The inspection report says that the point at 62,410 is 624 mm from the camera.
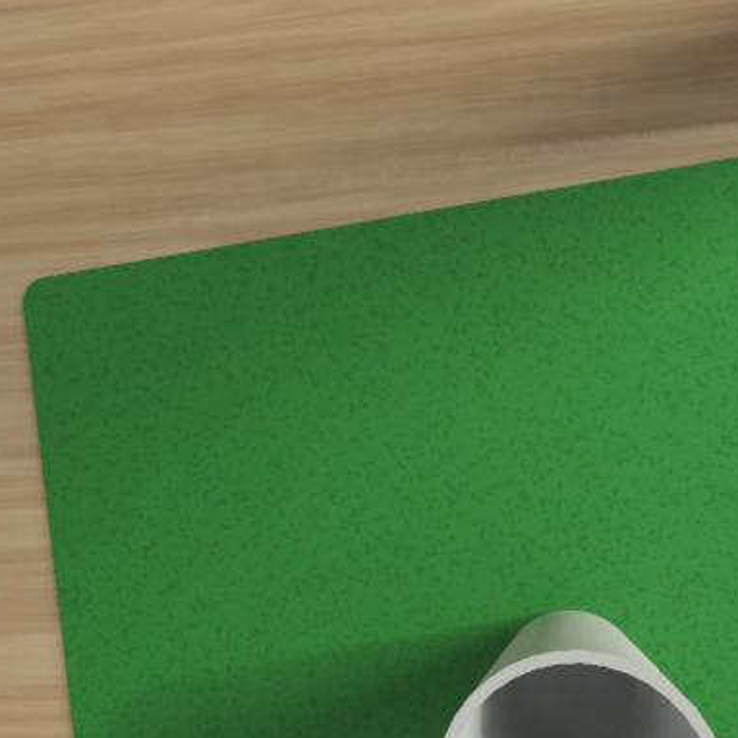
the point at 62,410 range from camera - 624 mm
